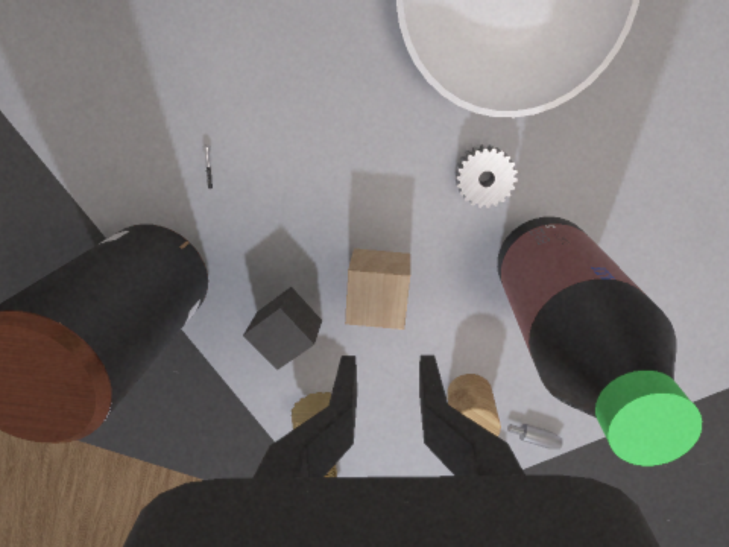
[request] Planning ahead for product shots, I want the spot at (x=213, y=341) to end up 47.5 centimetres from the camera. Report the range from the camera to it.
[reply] Roughly 34.7 centimetres.
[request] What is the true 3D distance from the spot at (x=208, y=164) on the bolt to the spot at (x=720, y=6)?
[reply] Roughly 27.9 centimetres.
